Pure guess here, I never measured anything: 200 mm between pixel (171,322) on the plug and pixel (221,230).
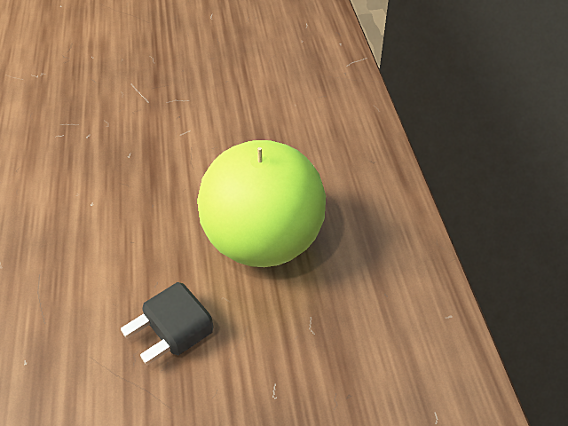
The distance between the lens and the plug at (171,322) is 378 mm.
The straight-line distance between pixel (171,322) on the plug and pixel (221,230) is 60 mm.
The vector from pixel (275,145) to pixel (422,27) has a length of 1015 mm.
